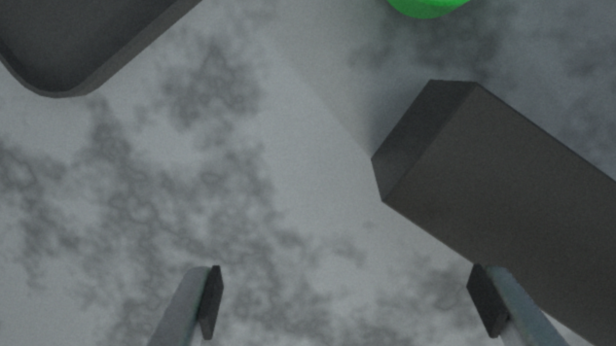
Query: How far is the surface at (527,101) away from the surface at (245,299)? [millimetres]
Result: Roughly 171 mm in a straight line.
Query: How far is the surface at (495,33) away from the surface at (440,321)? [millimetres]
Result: Close to 143 mm.
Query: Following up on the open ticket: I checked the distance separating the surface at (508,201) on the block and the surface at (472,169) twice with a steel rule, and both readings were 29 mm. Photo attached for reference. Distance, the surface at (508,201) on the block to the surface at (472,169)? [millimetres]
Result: It's 29 mm, as stated.
